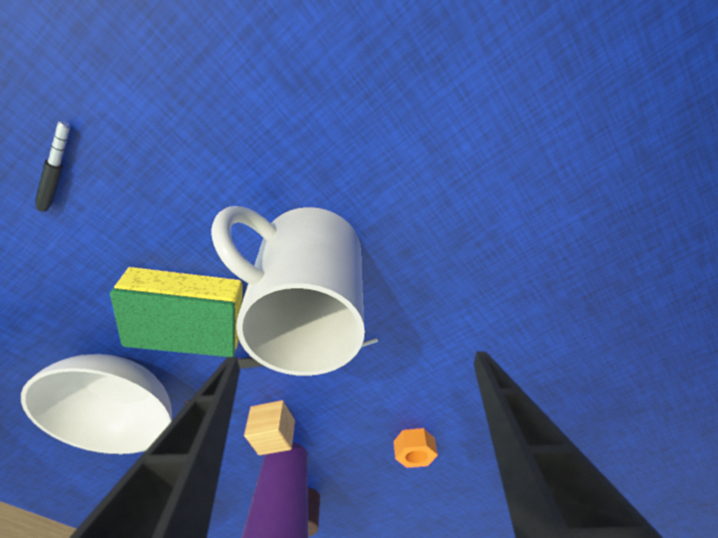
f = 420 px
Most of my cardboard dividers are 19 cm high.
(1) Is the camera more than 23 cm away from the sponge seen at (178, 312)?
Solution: Yes
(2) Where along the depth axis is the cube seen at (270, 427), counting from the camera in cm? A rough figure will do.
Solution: Around 39 cm
